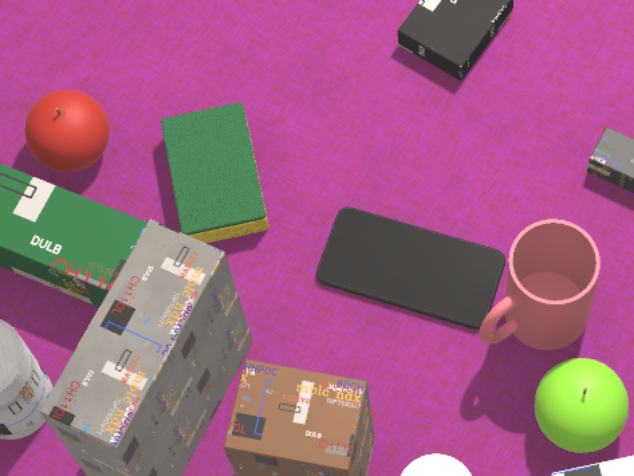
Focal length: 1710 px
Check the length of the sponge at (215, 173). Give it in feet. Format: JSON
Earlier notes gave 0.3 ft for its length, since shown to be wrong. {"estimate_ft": 0.4}
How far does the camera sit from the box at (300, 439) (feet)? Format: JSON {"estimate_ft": 4.1}
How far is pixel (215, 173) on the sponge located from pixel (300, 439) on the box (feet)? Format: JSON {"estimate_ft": 1}
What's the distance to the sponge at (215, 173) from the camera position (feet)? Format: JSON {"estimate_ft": 4.8}
